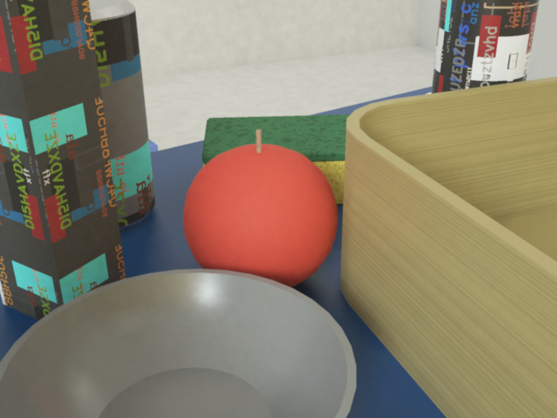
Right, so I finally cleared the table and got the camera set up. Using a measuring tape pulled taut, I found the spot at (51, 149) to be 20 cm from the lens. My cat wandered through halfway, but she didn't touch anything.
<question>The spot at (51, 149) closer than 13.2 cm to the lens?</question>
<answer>No.</answer>
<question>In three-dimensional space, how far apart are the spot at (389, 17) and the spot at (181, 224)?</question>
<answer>324.9 cm</answer>
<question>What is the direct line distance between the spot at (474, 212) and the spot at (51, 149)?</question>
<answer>It comes to 12.6 cm.</answer>
